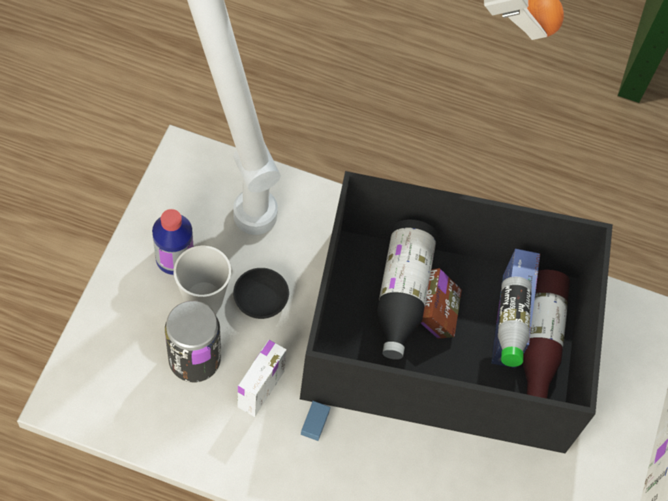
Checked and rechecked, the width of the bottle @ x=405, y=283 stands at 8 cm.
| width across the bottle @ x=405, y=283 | 8 cm |
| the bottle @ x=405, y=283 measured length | 26 cm |
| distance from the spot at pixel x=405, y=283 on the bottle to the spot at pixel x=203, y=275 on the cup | 38 cm |
